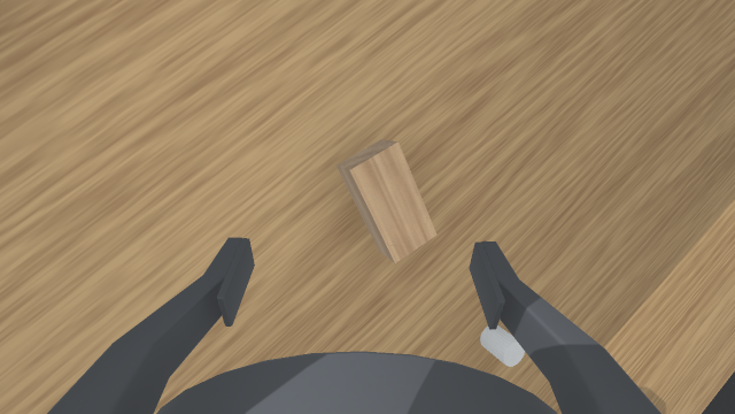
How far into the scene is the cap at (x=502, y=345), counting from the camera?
25.6 cm.
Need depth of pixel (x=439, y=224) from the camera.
23.7 cm.
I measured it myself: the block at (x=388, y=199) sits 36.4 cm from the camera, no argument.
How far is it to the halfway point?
18.2 cm.
